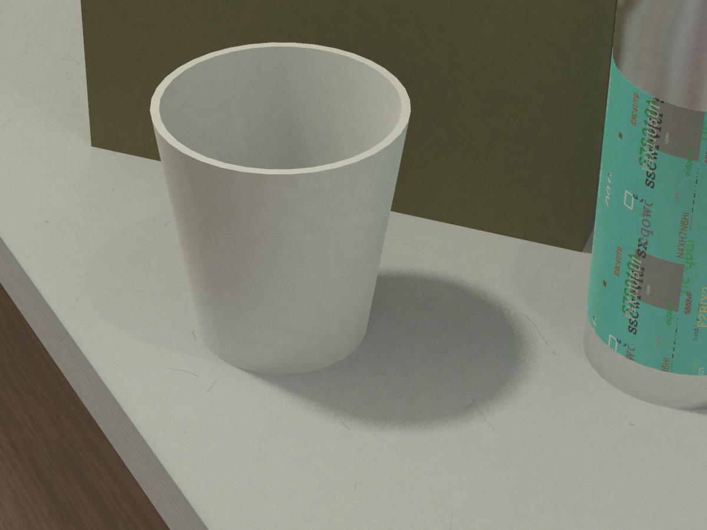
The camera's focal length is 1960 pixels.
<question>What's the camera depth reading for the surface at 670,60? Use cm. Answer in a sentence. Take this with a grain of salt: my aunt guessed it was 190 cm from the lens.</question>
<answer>The camera is separated from the surface at 670,60 by 60.4 cm.</answer>
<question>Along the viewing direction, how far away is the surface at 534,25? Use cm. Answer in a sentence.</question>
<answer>The distance between the lens and the surface at 534,25 is 70.5 cm.</answer>
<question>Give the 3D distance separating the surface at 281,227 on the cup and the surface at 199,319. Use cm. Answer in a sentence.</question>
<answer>A straight line from the surface at 281,227 on the cup to the surface at 199,319 would be 6.9 cm long.</answer>
